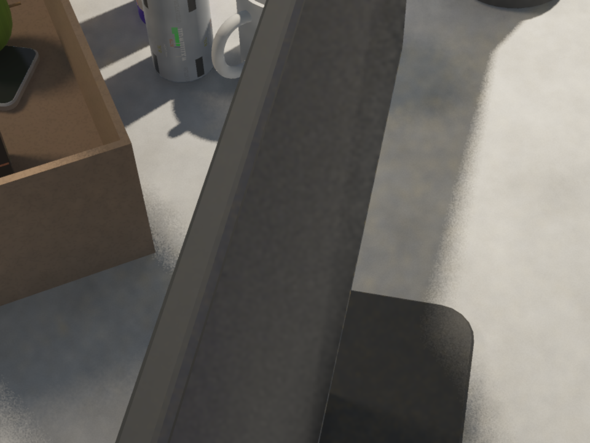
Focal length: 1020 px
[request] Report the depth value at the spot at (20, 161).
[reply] 803mm
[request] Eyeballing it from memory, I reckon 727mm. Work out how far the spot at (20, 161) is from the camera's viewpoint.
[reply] 803mm
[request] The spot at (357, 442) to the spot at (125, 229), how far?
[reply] 219mm
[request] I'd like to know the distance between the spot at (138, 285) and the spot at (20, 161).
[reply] 156mm
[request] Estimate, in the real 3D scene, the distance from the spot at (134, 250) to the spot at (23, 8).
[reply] 302mm
